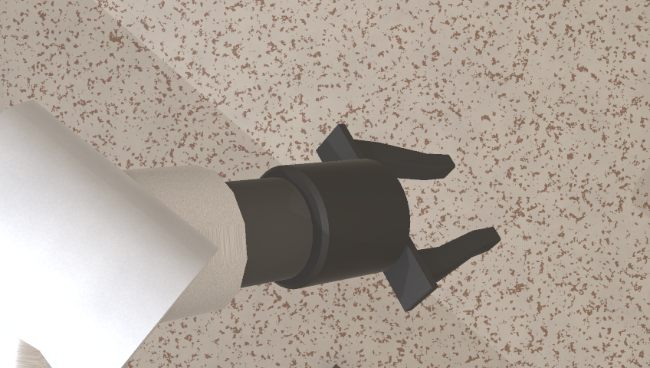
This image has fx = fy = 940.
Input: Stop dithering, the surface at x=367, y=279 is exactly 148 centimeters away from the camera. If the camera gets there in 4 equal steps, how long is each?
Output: 37 centimeters.
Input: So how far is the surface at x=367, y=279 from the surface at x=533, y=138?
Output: 34.3 centimeters.
